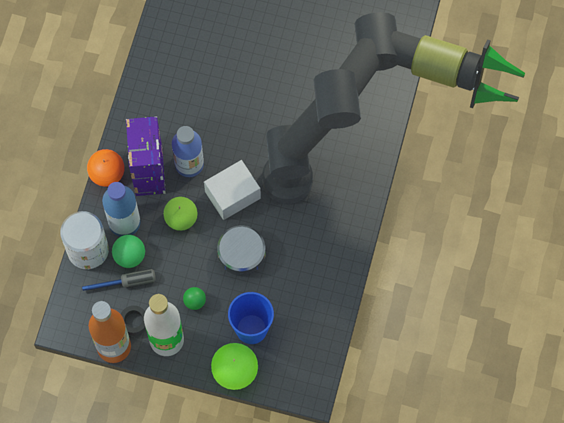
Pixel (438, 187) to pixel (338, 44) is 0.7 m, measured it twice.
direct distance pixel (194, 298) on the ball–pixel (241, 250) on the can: 0.1 m.
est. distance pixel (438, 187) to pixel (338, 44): 0.7 m.
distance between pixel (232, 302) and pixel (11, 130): 1 m.
